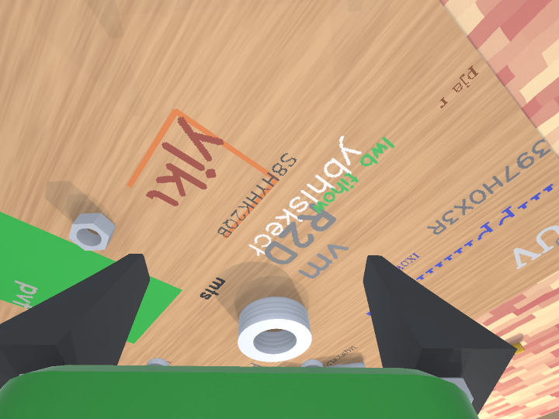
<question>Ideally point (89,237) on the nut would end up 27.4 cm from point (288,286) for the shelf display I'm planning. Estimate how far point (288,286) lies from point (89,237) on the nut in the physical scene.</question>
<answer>Approx. 13 cm.</answer>
